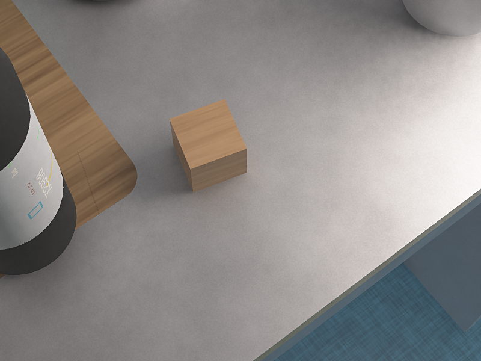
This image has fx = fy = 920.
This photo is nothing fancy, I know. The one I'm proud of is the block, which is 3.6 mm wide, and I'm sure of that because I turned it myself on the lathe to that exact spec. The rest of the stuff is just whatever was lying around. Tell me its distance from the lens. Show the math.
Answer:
3.6 mm can't be right, so I'll go by the picture.
Actual size ≈ 3.6 cm
Edges: (178, 156), (240, 133)
Size in pixels = √((240 − 178)² + (156 − 133)²) = 66 px
Depth = focal length × actual size / size in pixels = 920 × 3.6 / 66 = 50.2 cm
